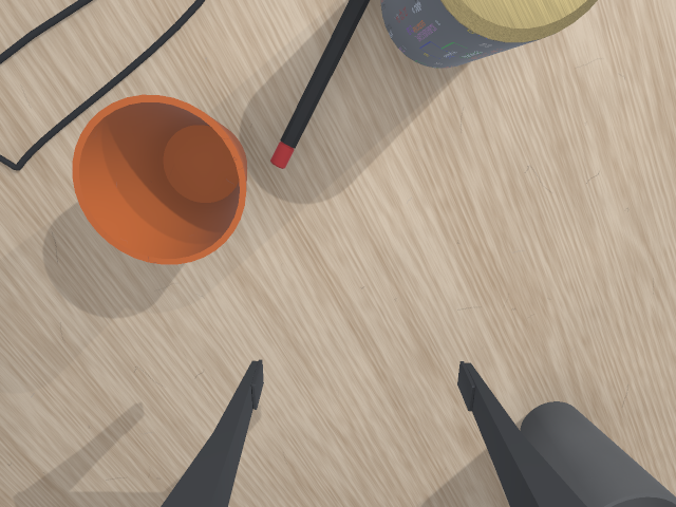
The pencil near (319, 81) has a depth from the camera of 25.3 cm.
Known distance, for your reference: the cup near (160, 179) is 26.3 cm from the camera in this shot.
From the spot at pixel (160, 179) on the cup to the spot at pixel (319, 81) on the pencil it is 11.1 cm.
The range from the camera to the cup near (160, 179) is 26.3 cm.
